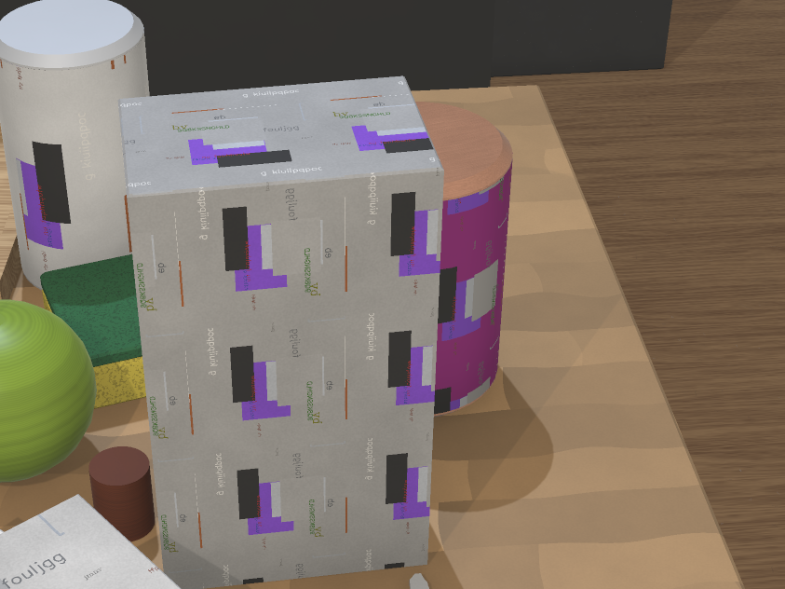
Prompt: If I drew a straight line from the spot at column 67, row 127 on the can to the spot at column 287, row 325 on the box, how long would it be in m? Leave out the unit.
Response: 0.202

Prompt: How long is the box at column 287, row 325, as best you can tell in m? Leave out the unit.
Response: 0.176

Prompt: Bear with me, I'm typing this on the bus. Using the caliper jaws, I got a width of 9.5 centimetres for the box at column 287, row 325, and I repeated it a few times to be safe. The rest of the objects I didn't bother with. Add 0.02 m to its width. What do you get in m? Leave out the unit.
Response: 0.115

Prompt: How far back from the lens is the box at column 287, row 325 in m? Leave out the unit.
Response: 0.498

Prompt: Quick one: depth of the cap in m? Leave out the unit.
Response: 0.568

